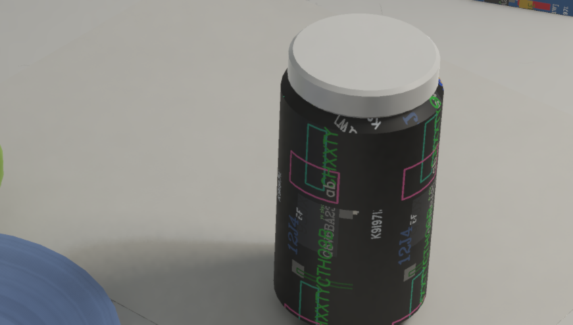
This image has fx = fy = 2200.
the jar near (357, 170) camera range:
1001 millimetres
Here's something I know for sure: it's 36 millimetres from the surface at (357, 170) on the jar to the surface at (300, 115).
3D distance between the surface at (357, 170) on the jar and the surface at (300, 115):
36 millimetres
